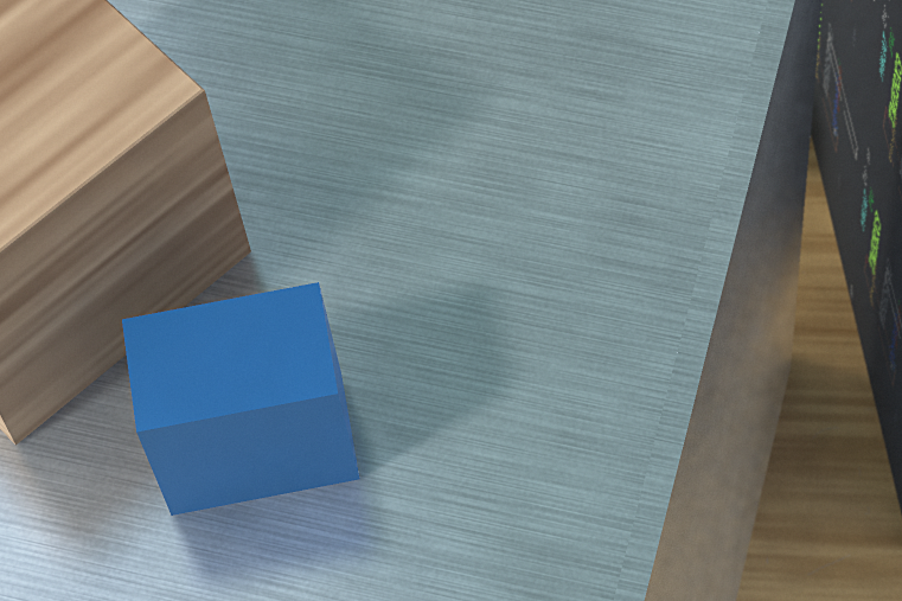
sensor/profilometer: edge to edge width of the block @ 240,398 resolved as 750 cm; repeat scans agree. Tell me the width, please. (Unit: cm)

That 750 cm doesn't fit this picture. I'd estimate 3.5 cm.

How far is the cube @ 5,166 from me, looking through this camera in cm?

Approx. 44.6 cm.

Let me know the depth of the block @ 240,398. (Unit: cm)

Approx. 44.8 cm.

